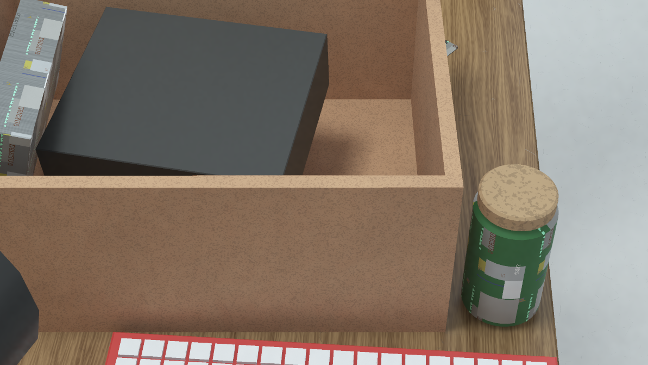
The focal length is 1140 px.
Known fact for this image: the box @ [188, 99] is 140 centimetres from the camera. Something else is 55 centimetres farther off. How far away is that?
195 centimetres.
